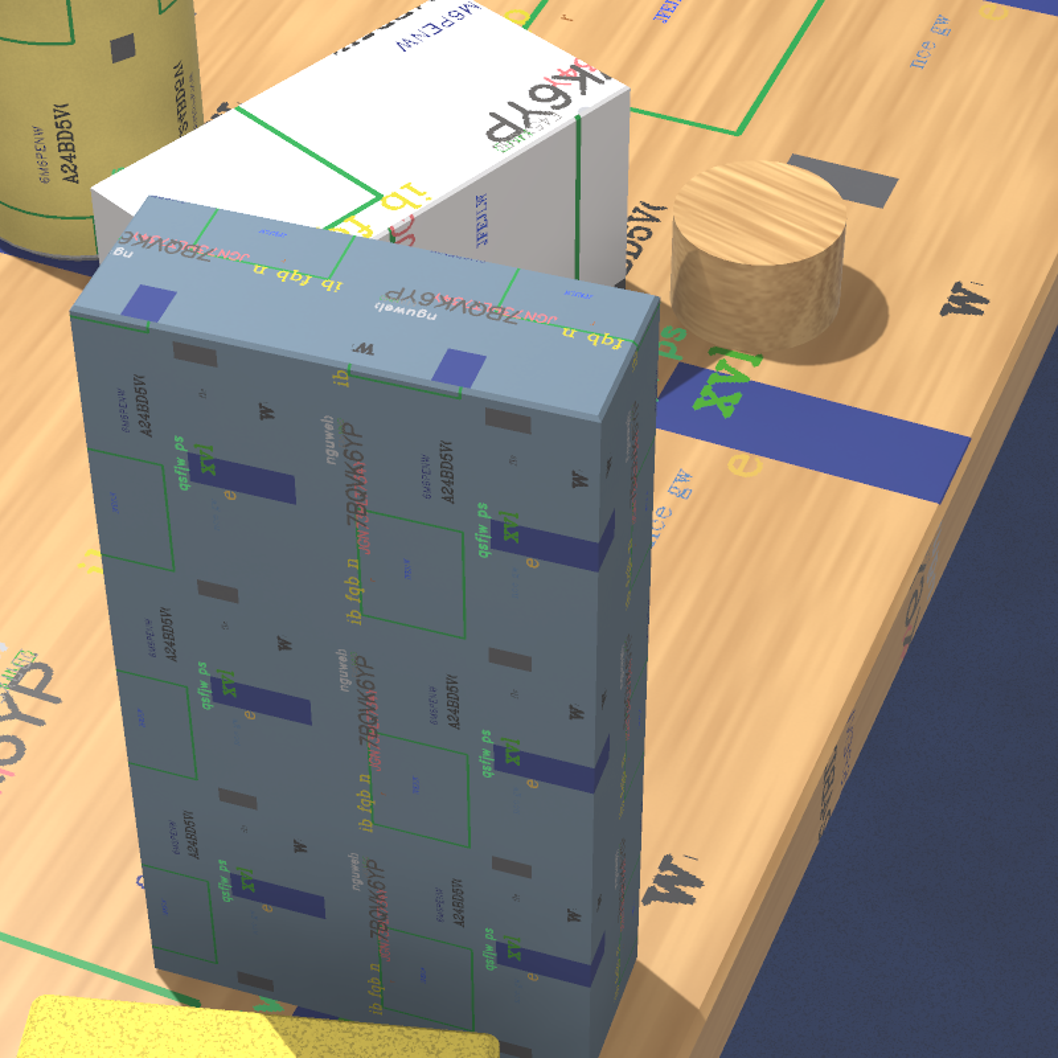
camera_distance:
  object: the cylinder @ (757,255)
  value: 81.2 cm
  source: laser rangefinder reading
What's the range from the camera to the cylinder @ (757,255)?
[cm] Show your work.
Distance = 81.2 cm (from the question)
So the depth is 81.2 cm.
